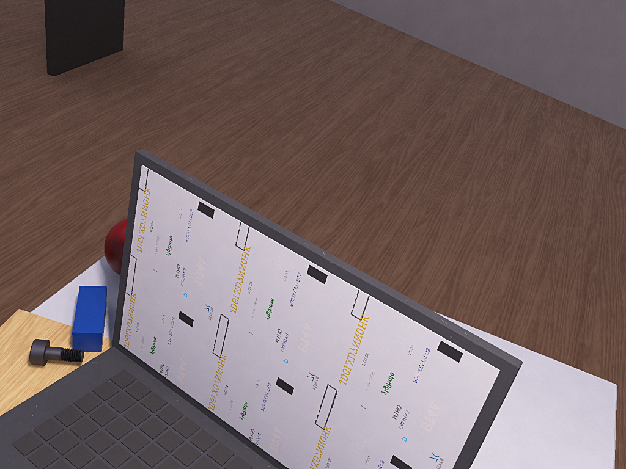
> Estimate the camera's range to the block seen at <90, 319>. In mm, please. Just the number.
627
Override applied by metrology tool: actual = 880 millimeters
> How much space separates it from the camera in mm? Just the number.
880
